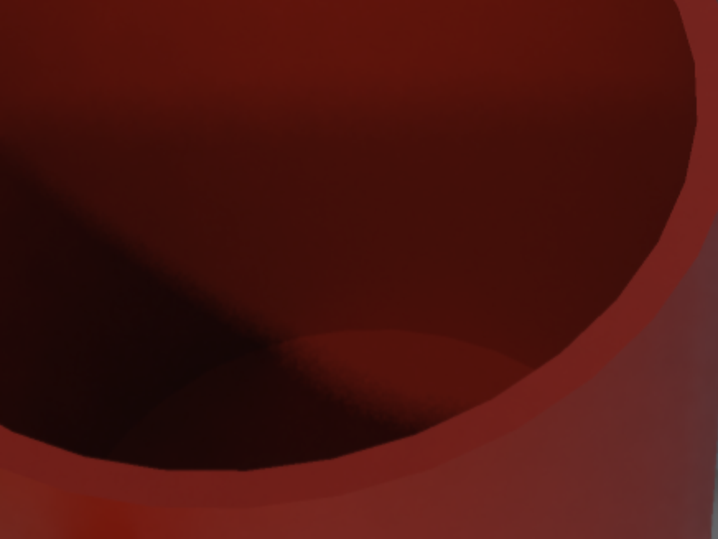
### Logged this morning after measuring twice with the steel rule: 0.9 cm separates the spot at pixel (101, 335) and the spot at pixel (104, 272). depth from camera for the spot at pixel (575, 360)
14.1 cm

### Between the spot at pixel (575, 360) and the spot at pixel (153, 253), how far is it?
8.7 cm

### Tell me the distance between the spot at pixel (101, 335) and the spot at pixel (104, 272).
0.9 cm

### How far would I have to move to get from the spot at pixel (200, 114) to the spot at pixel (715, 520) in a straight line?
7.3 cm

